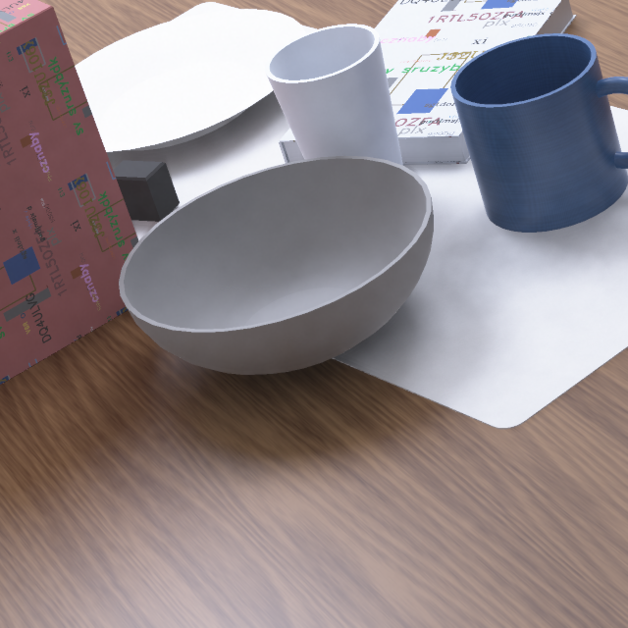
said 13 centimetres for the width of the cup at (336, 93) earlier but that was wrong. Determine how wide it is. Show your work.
Distance ≈ 156.4 cm
Edges: (283, 111), (388, 91)
Size in the image = √((388 - 283)² + (111 - 91)²) = 107 px
Focal length ≈ 2560 px
Actual size = distance × size in the image / focal length = 156.4 × 107 / 2560 = 6.5 cm
